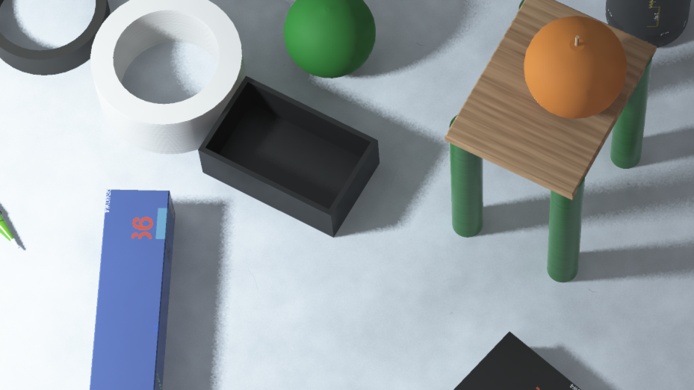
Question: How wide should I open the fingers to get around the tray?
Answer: 0.08m

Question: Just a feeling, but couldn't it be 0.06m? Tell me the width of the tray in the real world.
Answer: 0.08m

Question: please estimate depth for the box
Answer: 1.93m

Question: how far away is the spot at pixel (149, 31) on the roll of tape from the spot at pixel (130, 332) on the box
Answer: 0.25m

